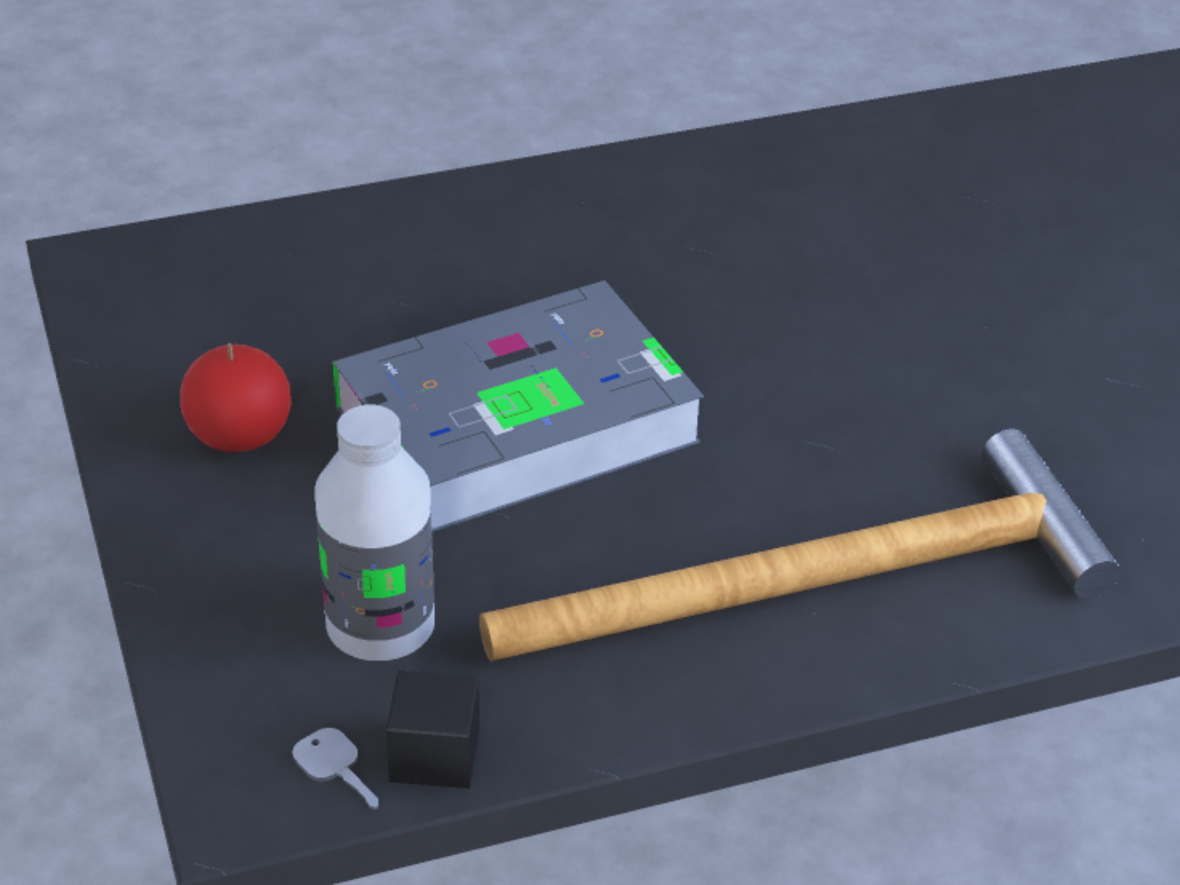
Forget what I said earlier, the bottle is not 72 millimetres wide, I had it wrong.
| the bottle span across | 54 millimetres. |
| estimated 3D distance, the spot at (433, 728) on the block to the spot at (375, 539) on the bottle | 97 millimetres. |
